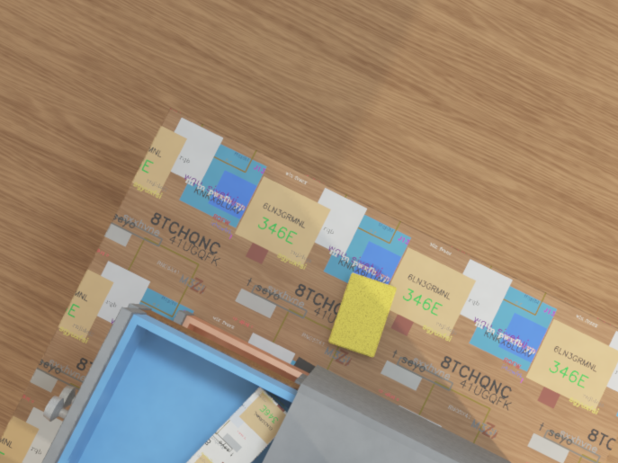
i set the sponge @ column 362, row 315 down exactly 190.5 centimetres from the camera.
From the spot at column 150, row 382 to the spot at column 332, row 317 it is 54 centimetres.
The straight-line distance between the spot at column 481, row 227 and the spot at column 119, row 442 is 154 centimetres.
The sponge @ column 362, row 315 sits 190.5 centimetres from the camera.
